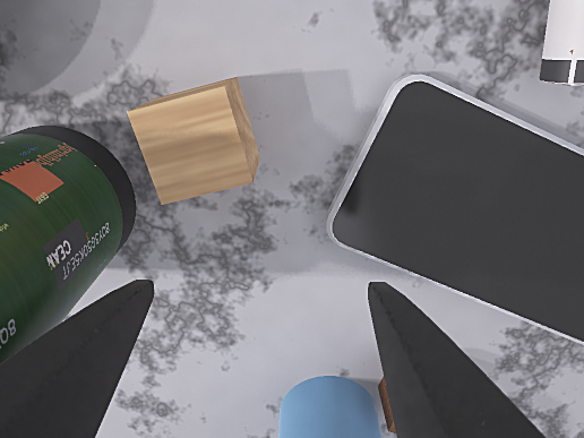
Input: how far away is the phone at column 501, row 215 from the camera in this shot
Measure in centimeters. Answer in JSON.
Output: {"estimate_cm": 17}
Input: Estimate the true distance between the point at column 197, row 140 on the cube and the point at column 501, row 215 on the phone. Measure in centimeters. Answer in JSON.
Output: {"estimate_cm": 11.2}
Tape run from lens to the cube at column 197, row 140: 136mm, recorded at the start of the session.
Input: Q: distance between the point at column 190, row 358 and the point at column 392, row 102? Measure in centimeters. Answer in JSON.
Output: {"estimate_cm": 13.5}
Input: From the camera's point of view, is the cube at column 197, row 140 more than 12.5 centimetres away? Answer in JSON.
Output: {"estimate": true}
